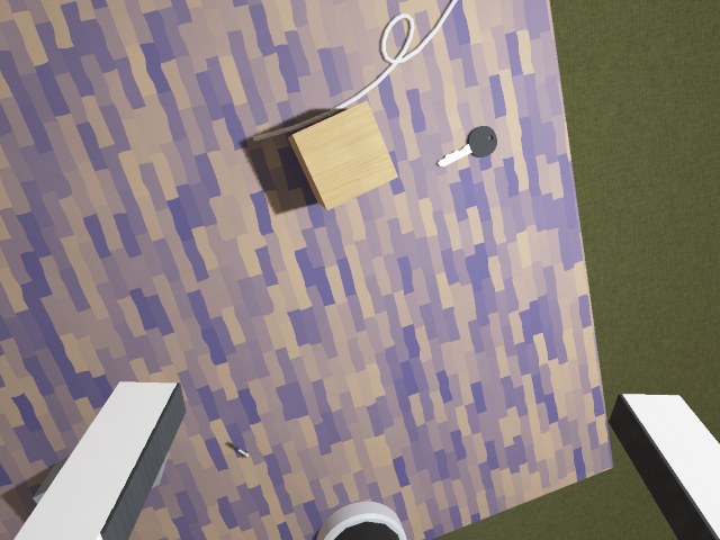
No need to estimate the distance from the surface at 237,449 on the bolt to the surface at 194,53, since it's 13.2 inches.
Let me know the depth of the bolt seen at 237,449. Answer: 17.2 inches
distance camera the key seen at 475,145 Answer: 16.5 inches
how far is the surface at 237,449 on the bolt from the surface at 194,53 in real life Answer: 13.2 inches
